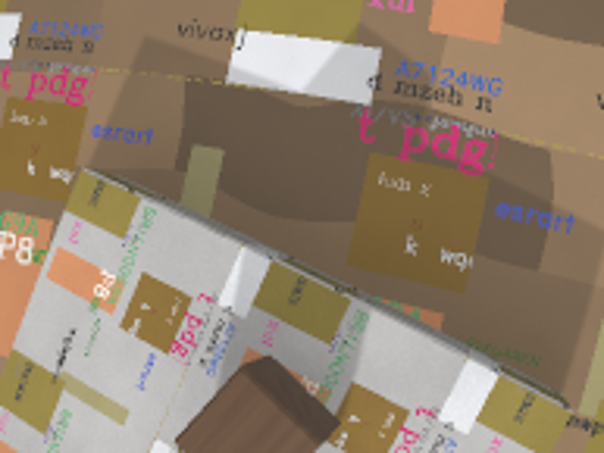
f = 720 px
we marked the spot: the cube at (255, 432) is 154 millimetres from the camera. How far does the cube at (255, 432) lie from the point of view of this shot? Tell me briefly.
That's given as 154 millimetres.
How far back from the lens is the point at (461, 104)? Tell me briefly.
Depth: 198 millimetres.
